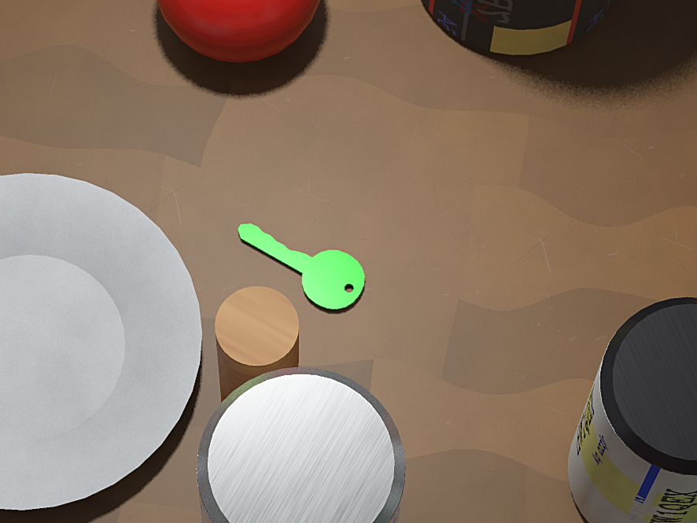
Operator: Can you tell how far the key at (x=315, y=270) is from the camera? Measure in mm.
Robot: 1053 mm
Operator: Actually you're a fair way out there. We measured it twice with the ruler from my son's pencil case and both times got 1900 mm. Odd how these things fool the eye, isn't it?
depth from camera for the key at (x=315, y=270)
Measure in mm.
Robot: 1900 mm
